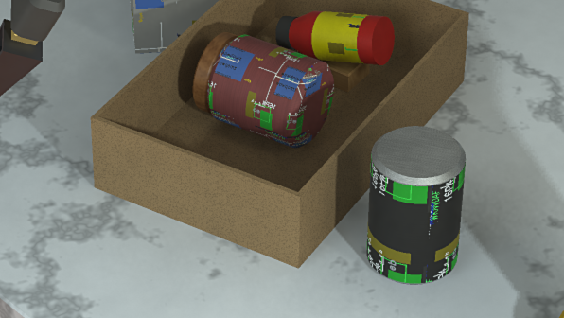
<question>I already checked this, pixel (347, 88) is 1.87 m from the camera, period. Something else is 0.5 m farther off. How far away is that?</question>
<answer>2.37 m</answer>
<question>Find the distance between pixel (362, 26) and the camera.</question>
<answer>1.83 m</answer>
